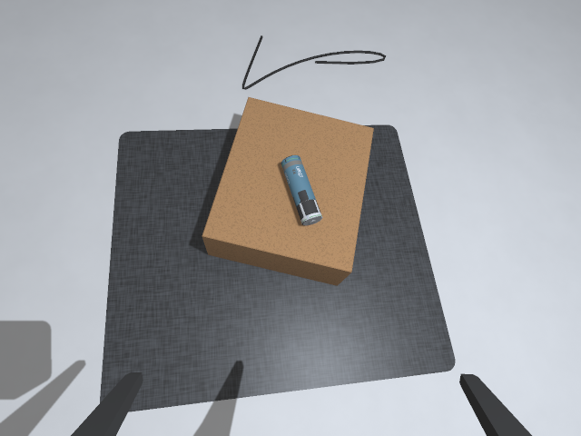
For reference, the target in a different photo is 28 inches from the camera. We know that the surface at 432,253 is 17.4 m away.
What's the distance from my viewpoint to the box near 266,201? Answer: about 14.7 inches
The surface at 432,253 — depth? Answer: I think there's been a mix-up: it looks like 17.4 inches, not 17.4 m.
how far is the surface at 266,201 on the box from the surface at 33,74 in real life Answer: about 14.4 inches
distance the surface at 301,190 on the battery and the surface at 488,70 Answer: about 16.3 inches
